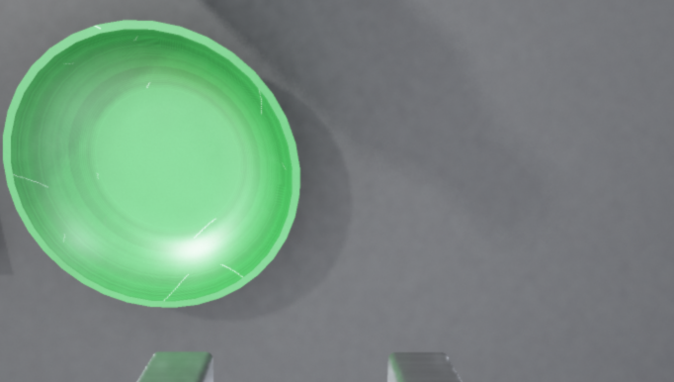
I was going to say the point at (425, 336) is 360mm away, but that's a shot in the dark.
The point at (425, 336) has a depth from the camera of 271mm.
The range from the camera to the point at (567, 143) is 240mm.
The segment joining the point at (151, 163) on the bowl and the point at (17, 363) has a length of 136mm.
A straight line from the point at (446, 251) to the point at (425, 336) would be 46mm long.
